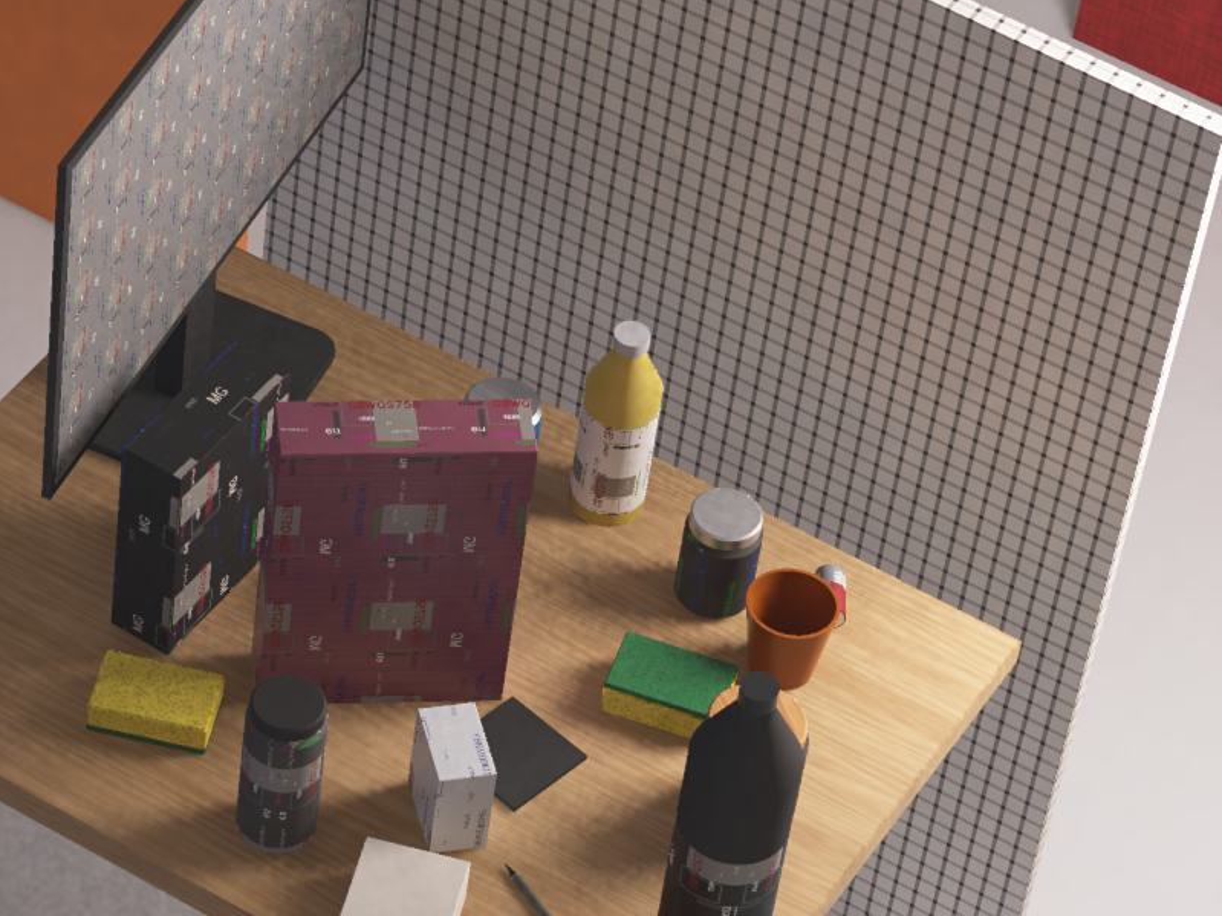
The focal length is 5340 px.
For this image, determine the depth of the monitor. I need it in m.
roughly 4.33 metres
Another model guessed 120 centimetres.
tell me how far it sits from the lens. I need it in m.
roughly 4.33 metres
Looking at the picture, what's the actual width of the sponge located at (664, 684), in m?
roughly 0.09 metres
